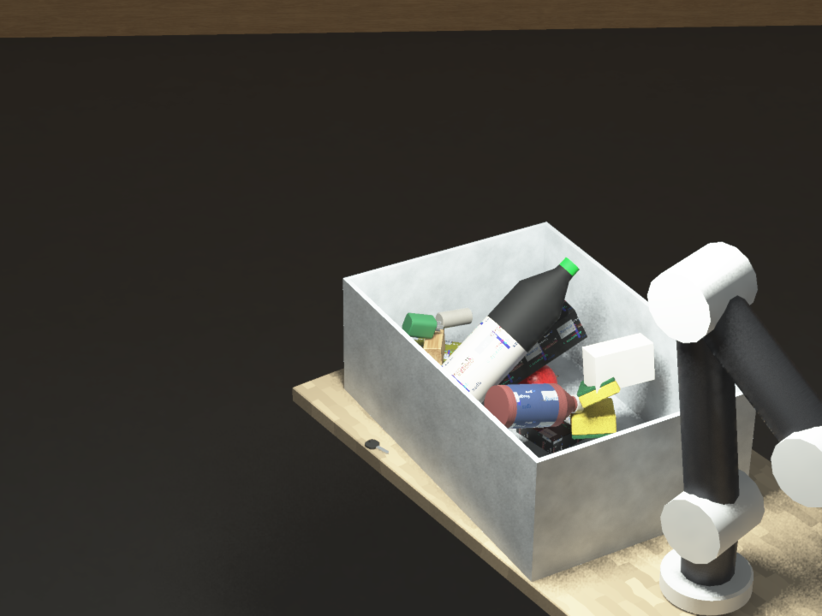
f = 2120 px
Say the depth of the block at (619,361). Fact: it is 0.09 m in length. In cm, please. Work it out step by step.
Physical size ~ 9.0 cm, as given
Opposite edges: (584, 371), (653, 354)
Apparent size = sqrt((653 - 584)**2 + (371 - 354)**2) = 71 px
Depth = focal length * physical size / apparent size = 2120 * 9.0 / 71 = 268.7 cm
